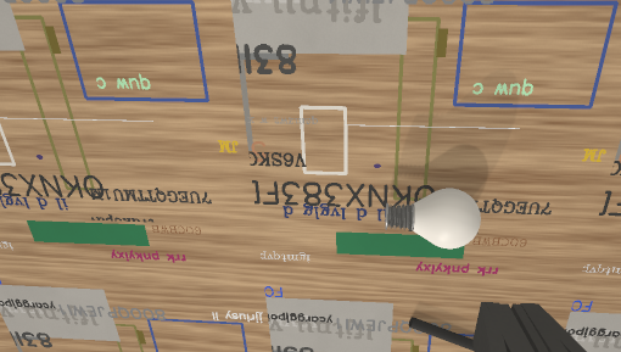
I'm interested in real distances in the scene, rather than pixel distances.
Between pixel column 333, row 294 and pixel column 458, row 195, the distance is 4 in.
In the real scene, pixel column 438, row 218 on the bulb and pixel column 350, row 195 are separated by 2 in, point to point.
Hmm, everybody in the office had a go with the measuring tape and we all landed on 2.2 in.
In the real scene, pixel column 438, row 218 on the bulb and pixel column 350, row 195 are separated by 2.2 in, point to point.
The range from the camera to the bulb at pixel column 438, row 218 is 6.8 in.
